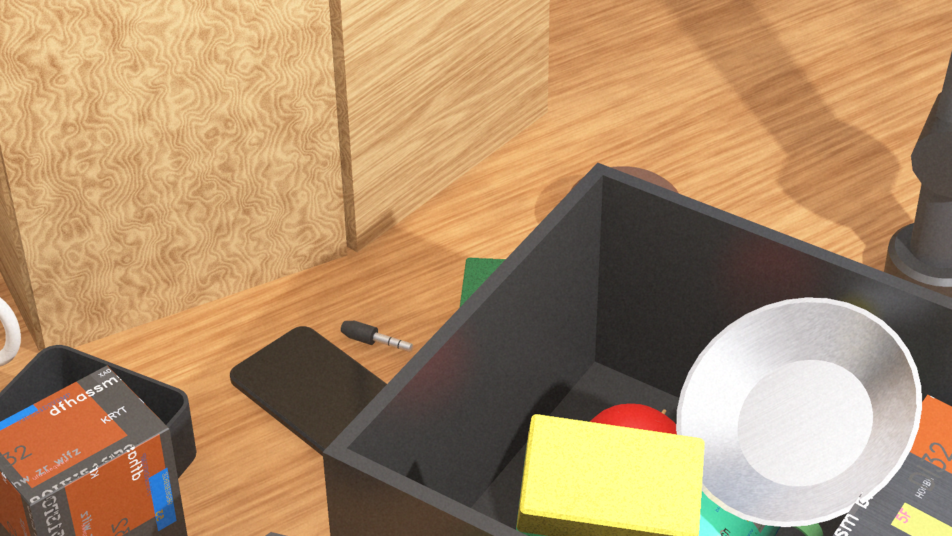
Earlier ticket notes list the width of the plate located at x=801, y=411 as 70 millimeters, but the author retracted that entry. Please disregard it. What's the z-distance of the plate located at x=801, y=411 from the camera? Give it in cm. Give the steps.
Real size ~ 13.0 cm
Endpoints: (703, 454), (913, 361)
Apparent size = sqrt((913 - 703)**2 + (454 - 361)**2) = 230 px
Focal length ~ 1920 px
Distance from the camera = focal length * real size / apparent size = 1920 * 13.0 / 230 = 108.5 cm
